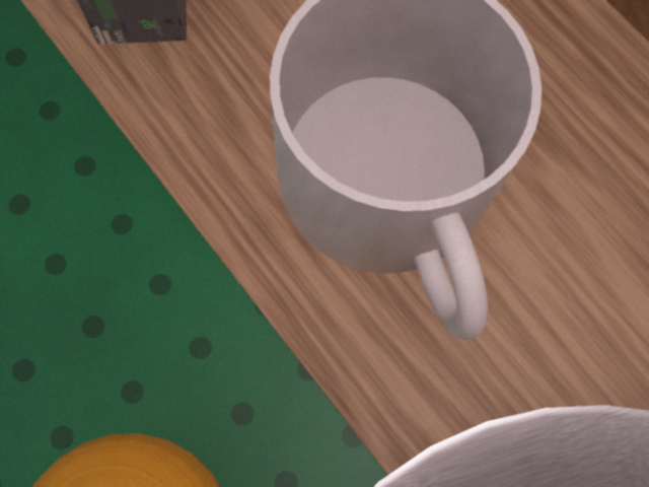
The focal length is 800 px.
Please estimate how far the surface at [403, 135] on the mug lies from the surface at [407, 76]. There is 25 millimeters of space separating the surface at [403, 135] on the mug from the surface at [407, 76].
25 millimeters

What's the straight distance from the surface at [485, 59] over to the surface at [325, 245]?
88 millimeters

